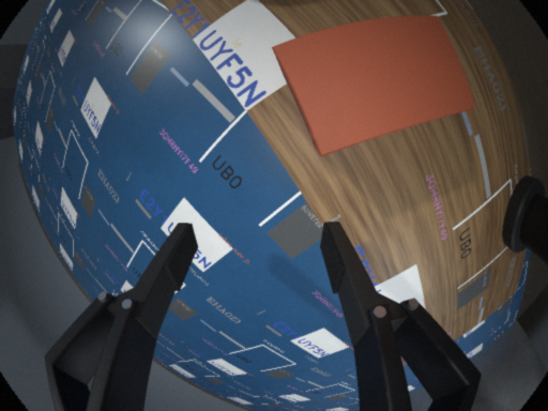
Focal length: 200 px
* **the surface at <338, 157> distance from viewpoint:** 5 in
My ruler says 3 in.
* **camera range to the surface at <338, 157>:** 3 in
